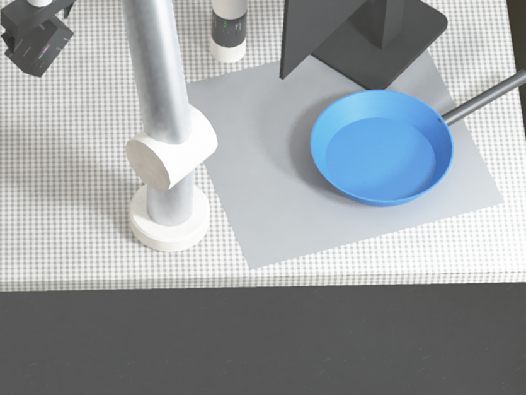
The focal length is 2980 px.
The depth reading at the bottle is 5.06m.
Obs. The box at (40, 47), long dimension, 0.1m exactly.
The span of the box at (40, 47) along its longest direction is 0.1m.
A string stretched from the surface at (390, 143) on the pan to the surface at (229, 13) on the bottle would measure 0.34m.
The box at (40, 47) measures 0.06m across.
